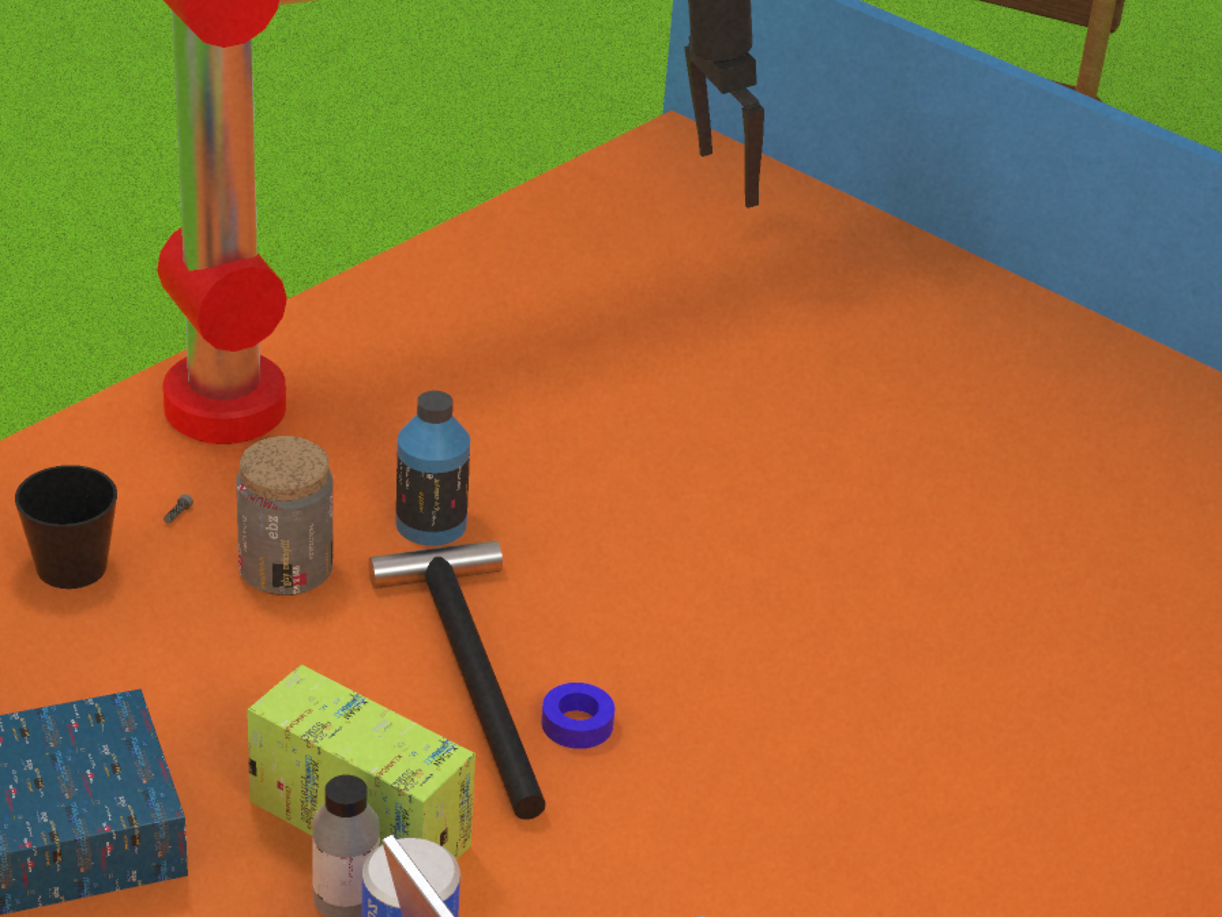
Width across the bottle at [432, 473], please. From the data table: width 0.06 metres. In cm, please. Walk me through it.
Actual size = 6.0 cm (given)
No estimate is needed, so the answer is 6.0 cm.
